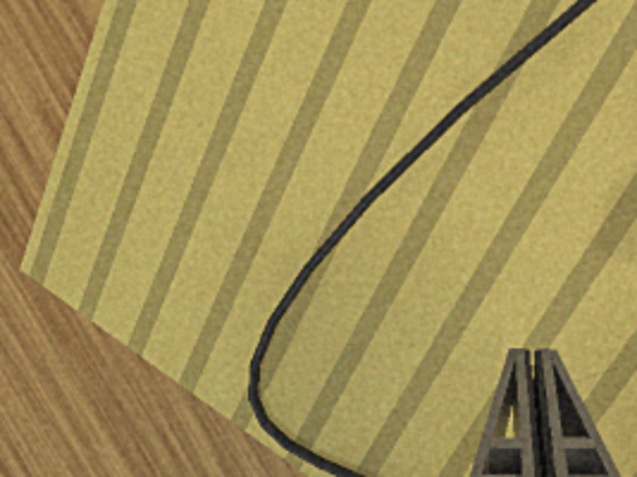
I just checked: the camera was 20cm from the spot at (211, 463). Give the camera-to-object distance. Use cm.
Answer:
You said it's 20 cm.
